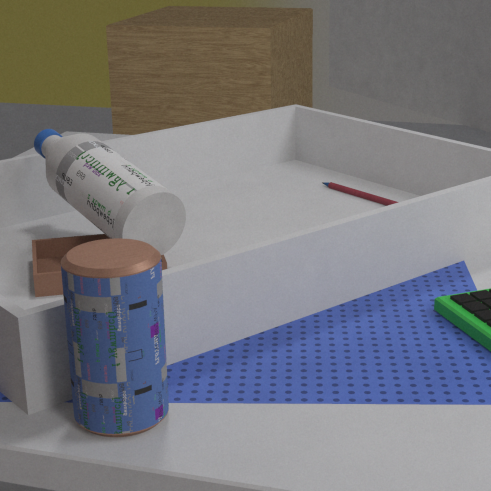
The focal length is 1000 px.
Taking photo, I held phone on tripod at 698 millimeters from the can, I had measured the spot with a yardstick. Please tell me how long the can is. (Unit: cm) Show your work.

Distance ≈ 69.8 cm (from the question)
Endpoints: (108, 238), (126, 436)
Size in the image = √((126 - 108)² + (436 - 238)²) = 199 px
Physical size = distance × size in the image / focal length = 69.8 × 199 / 1000 = 13.9 cm
